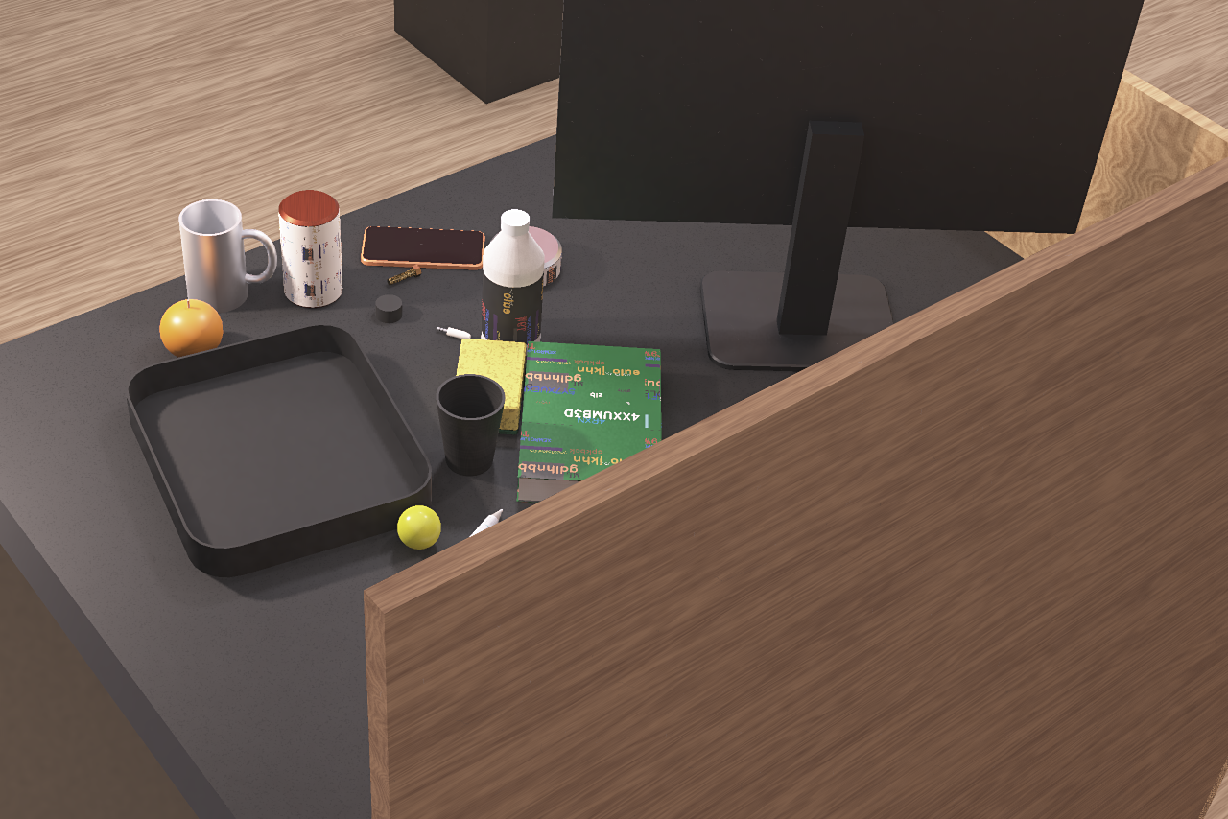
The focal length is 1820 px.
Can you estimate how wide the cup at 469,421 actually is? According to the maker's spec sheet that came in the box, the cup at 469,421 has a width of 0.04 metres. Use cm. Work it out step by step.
Real span ≈ 4.0 cm (from the question)
So the width is 4.0 cm.
